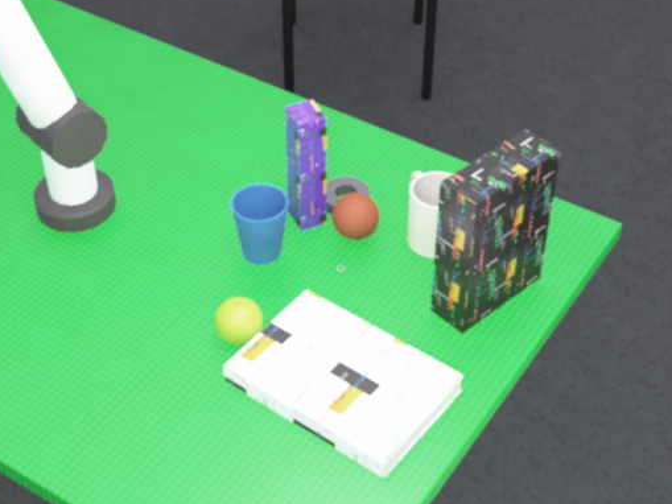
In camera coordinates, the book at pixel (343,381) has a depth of 1.5 m.
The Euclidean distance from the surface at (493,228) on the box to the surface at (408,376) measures 0.2 m.
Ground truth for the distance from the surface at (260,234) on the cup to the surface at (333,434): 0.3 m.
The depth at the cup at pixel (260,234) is 1.5 m.
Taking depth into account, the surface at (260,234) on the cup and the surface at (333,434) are 0.3 m apart.
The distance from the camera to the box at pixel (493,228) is 1.4 m.
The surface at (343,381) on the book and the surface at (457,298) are 0.2 m apart.
